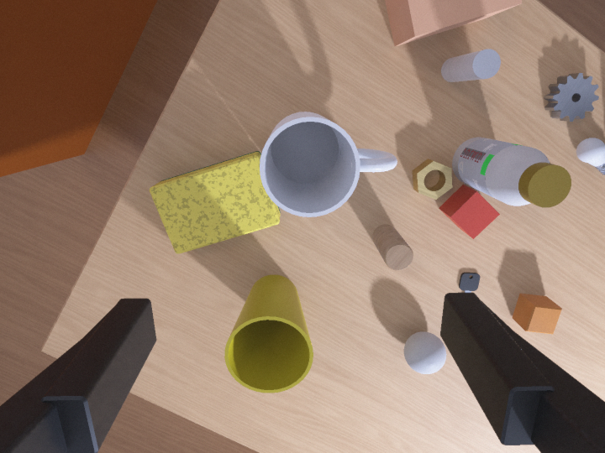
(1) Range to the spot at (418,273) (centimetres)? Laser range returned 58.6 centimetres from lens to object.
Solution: 58.6 centimetres
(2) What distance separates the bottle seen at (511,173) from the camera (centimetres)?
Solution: approximately 41.4 centimetres
